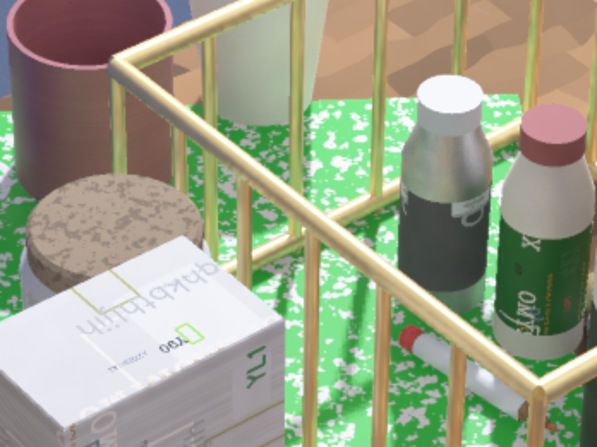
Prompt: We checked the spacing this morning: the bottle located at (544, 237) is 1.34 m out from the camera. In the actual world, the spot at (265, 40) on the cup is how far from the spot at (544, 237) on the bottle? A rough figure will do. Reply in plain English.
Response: Straight line: 0.22 m.

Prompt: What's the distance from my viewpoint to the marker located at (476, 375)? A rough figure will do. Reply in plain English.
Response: The depth is 1.36 m.

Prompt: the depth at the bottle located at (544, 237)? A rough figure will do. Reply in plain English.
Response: The depth is 1.34 m.

